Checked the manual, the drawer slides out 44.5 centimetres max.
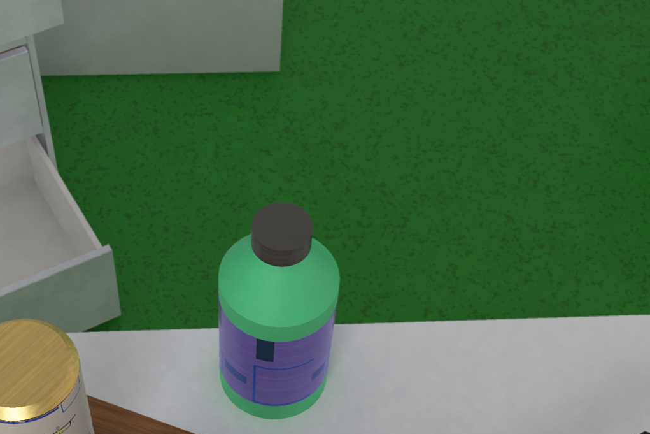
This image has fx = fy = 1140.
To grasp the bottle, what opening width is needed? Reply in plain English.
That'd be about 6.1 centimetres.
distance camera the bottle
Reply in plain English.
Its depth is about 56.5 centimetres.
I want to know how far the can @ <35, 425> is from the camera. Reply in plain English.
It's 49.8 centimetres away.
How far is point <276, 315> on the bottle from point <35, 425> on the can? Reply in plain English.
My estimate is 13.4 centimetres.
